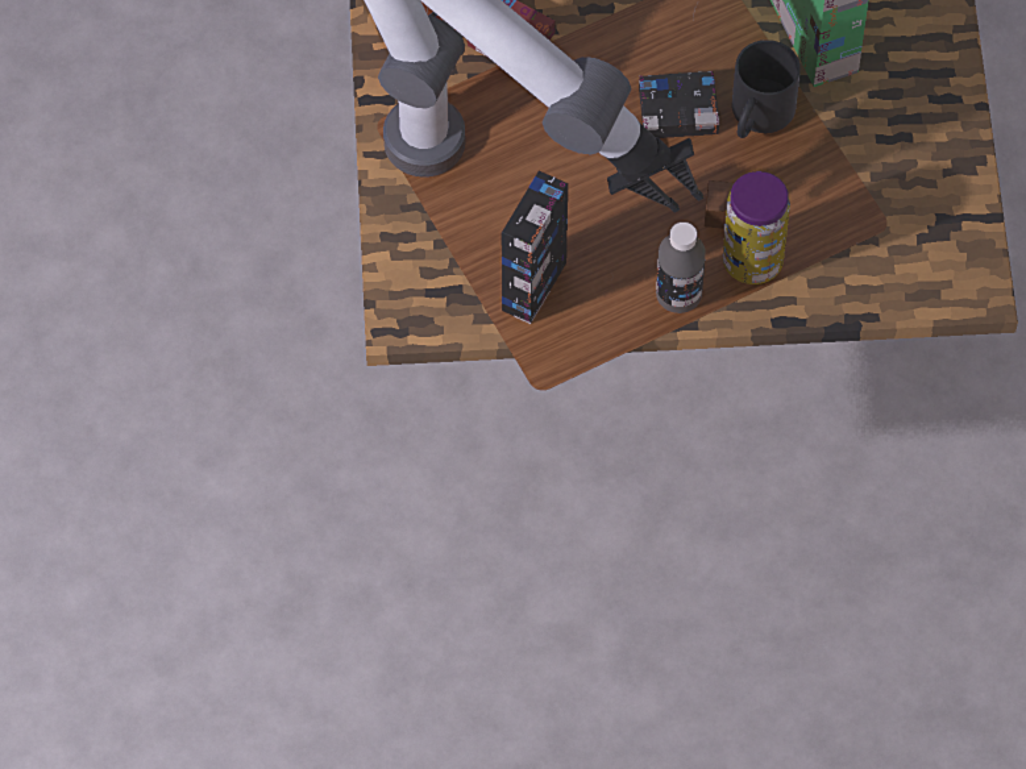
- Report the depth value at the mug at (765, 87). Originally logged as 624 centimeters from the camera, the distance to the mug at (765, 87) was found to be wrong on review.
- Around 488 centimeters
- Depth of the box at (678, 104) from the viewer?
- Around 484 centimeters
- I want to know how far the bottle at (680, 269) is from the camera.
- Around 465 centimeters
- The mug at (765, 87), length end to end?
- Around 11 centimeters
